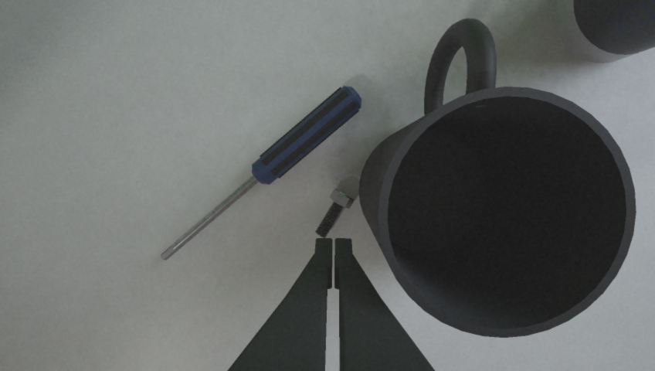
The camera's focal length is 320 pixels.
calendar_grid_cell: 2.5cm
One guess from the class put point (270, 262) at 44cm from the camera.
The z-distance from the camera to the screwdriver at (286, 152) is 18cm.
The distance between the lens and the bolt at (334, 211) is 19cm.
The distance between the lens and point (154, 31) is 20cm.
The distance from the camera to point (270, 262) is 21cm.
